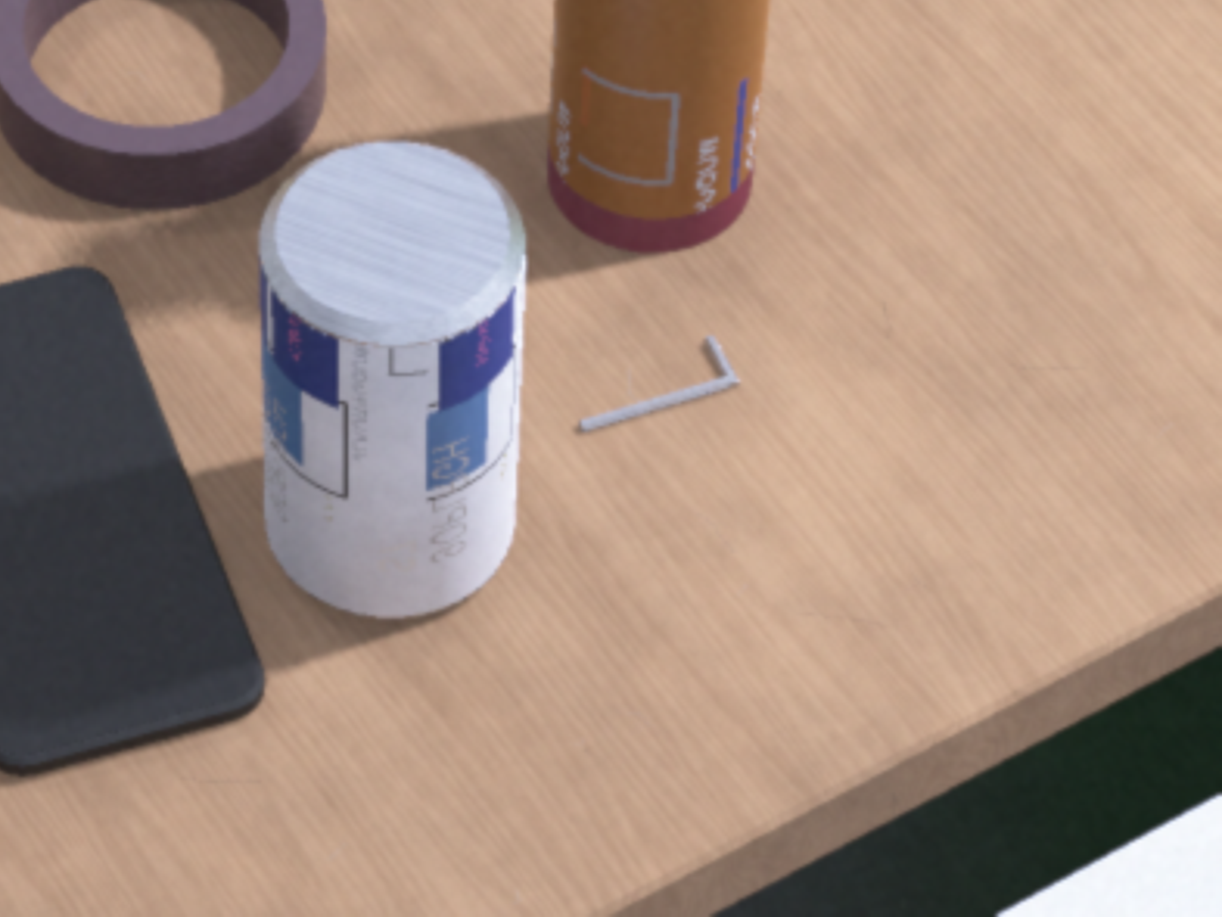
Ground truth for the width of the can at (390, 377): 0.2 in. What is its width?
That 0.2 in doesn't fit this picture. I'd estimate 0.2 feet.
